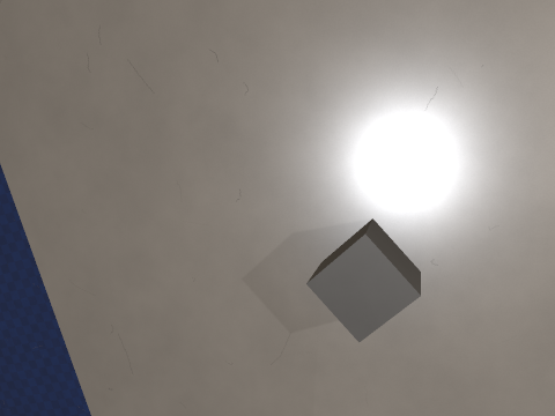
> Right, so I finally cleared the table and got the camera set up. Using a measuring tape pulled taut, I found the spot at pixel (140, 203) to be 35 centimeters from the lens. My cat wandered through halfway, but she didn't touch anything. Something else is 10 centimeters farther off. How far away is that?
45 centimeters
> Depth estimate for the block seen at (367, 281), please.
26.5 centimeters
